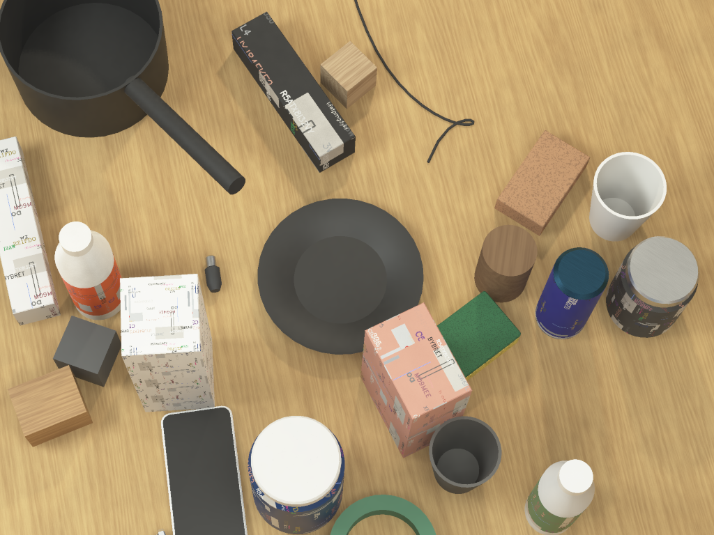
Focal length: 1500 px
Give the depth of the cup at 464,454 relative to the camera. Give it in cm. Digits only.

149

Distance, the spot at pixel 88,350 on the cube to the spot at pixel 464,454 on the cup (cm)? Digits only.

38

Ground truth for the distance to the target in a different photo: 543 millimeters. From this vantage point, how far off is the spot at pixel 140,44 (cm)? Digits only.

164

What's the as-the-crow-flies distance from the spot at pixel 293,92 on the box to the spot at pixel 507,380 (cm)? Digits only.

38

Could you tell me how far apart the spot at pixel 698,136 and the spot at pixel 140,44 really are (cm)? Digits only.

61

